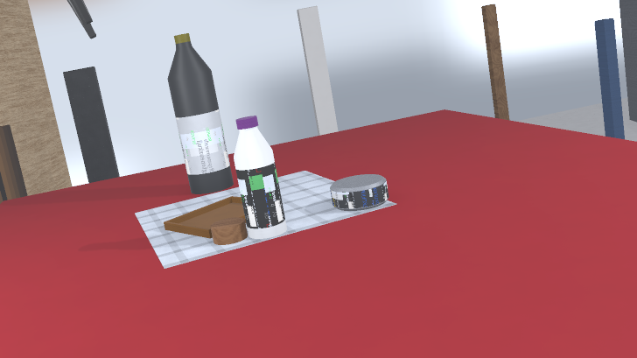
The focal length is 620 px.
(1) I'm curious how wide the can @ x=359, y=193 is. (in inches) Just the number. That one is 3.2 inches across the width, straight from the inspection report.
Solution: 3.2
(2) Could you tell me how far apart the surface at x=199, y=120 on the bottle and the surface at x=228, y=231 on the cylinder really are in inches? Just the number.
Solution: 14.8
